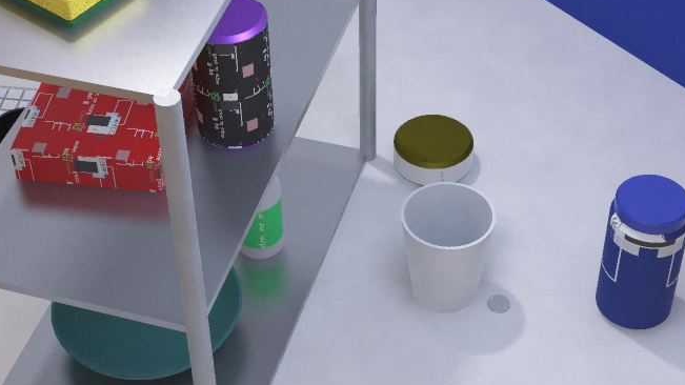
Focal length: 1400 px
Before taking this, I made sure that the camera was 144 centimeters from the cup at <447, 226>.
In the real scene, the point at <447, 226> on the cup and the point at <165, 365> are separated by 32 centimeters, point to point.
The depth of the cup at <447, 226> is 144 centimeters.
